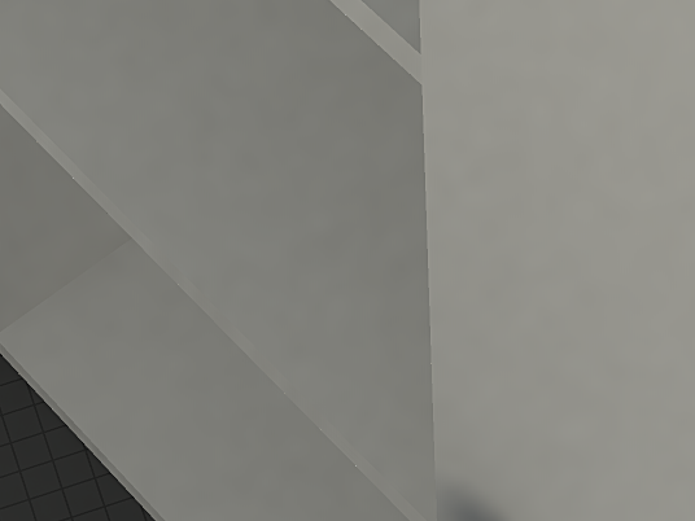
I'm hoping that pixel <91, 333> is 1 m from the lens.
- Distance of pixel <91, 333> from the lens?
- The camera is 0.77 m from pixel <91, 333>.
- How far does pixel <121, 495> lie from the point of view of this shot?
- I'd say 0.752 m.
